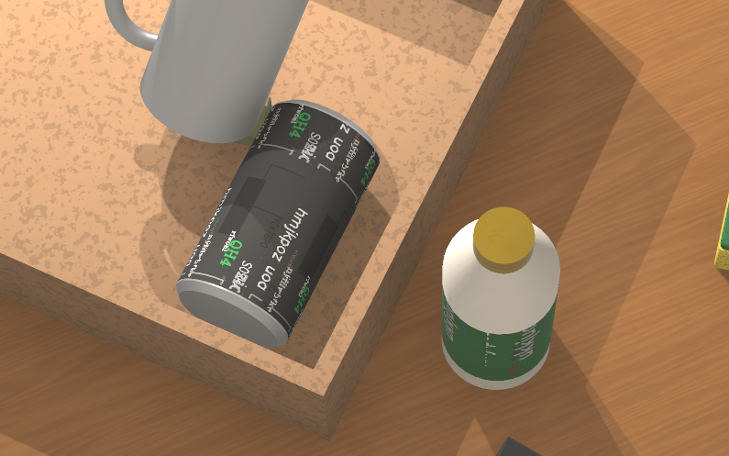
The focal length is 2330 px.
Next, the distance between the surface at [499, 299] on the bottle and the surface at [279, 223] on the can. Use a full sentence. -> Measured in 3D, the distance from the surface at [499, 299] on the bottle to the surface at [279, 223] on the can is 13.7 centimetres.
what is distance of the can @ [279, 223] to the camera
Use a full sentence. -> The depth at the can @ [279, 223] is 121.9 centimetres.
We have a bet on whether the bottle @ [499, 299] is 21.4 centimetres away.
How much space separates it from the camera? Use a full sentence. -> The z-distance from the camera to the bottle @ [499, 299] is 114.9 centimetres.
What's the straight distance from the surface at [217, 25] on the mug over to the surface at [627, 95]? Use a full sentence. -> Between the surface at [217, 25] on the mug and the surface at [627, 95], the distance is 25.1 centimetres.
